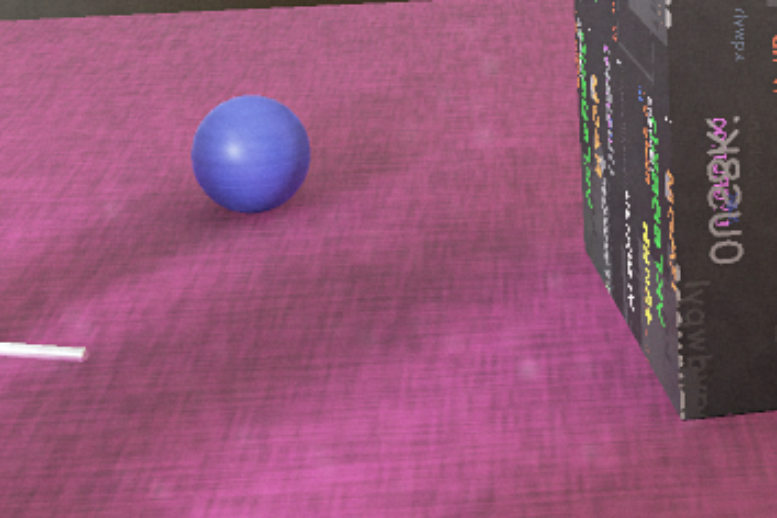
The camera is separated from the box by 56.1 centimetres.
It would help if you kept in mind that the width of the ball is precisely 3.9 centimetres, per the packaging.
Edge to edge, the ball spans 3.9 centimetres.
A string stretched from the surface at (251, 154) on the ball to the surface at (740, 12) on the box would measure 25.7 centimetres.
